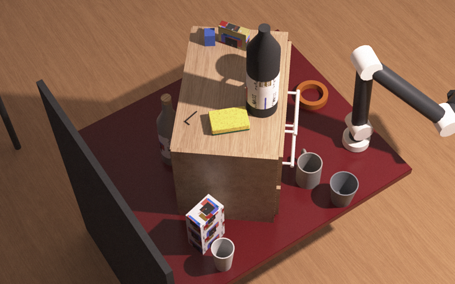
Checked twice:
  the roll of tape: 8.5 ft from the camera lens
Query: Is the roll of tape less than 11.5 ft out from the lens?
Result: yes
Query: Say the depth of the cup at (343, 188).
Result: 7.7 ft
